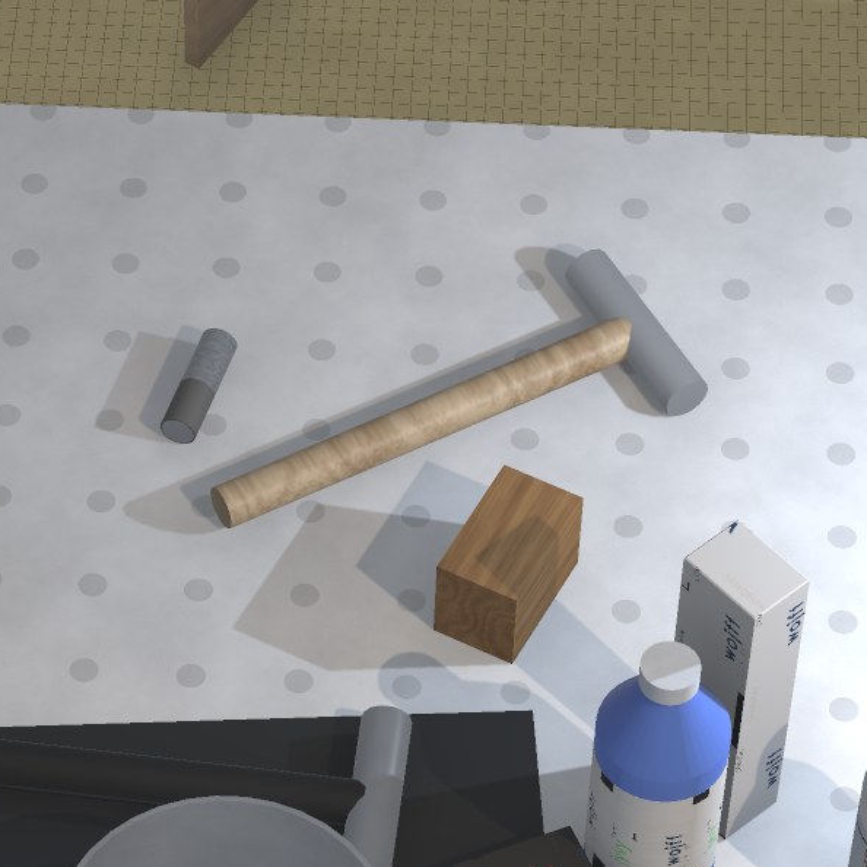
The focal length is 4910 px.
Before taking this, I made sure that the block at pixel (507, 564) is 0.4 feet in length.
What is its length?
0.4 feet.
